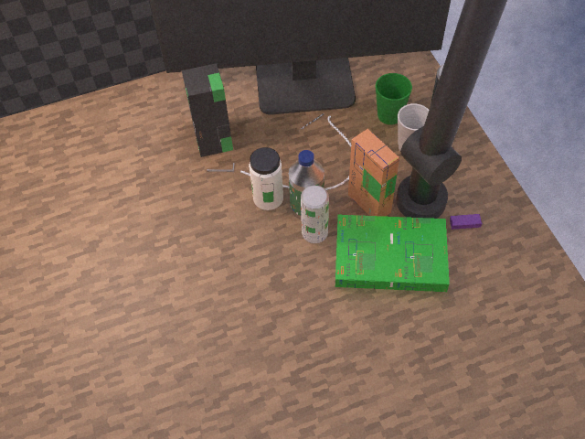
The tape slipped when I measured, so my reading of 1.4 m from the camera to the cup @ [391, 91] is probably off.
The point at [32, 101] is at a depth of 2 m.
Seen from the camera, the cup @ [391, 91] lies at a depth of 1.6 m.
